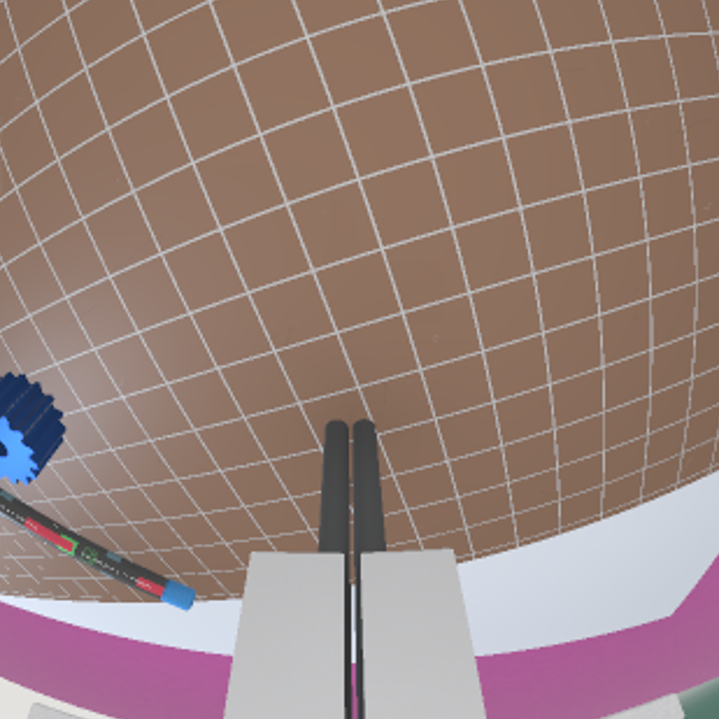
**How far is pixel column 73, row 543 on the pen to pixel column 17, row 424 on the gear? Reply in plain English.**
The straight-line distance between pixel column 73, row 543 on the pen and pixel column 17, row 424 on the gear is 2.9 inches.

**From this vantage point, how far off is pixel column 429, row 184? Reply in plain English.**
Along the camera's viewing axis, pixel column 429, row 184 is 3.9 inches out.

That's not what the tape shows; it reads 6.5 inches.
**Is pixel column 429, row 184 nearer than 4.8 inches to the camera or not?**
no

